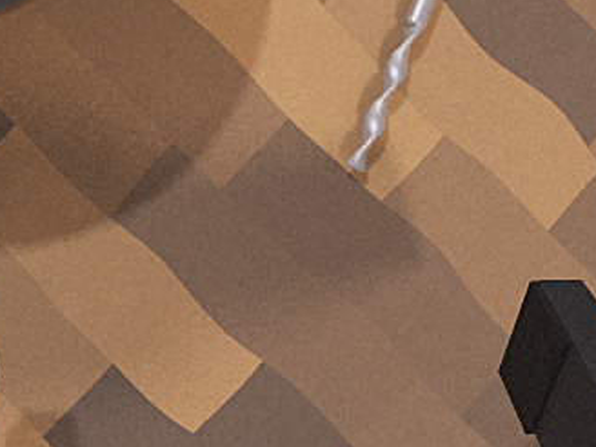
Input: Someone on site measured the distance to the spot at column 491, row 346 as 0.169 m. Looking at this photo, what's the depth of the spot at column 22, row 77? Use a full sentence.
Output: The camera depth at the spot at column 22, row 77 is 0.147 m.
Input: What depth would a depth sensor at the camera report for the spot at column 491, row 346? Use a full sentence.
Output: The spot at column 491, row 346 sits 0.169 m from the camera.
